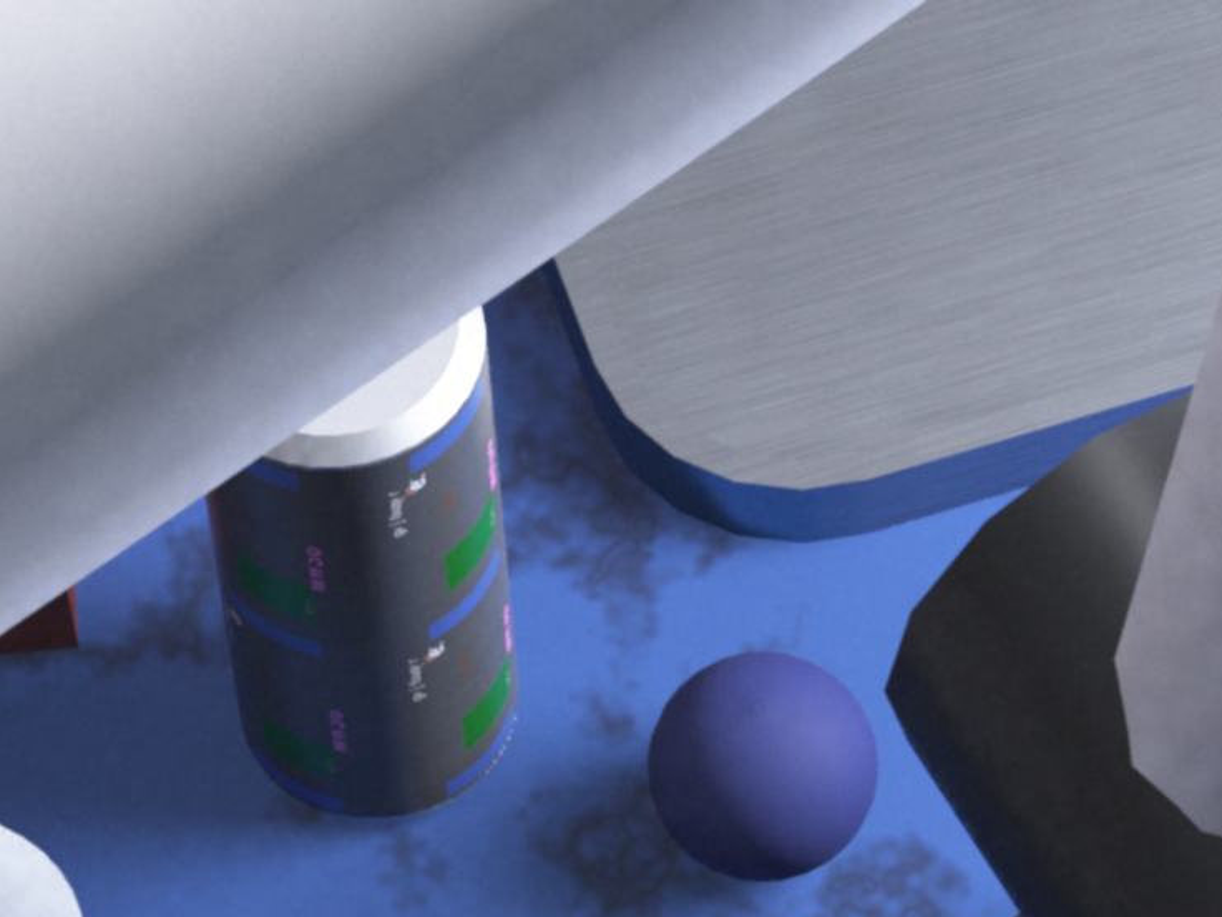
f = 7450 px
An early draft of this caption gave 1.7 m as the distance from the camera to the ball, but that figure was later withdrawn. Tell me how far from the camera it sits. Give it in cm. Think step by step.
True span ≈ 4.2 cm
Opposite edges: (648, 766), (877, 766)
Apparent span = 877 - 648 = 229 px
Depth = focal length * true span / apparent span = 7450 * 4.2 / 229 = 136.6 cm
